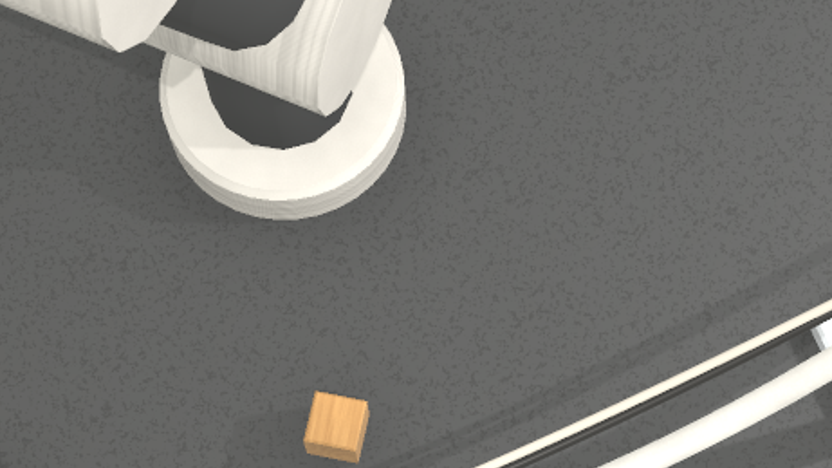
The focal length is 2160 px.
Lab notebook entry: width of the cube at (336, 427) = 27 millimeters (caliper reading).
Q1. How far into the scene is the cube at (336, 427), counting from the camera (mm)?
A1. 1039 millimeters.

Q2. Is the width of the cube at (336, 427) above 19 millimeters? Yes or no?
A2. Yes.

